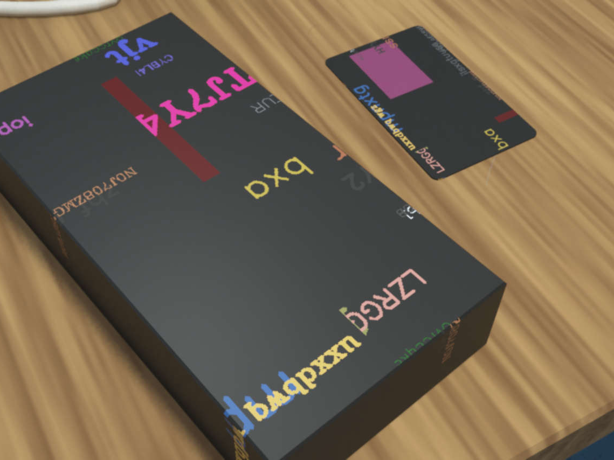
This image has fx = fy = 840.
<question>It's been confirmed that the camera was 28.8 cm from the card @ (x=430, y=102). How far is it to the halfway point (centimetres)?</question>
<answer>14.4 centimetres</answer>
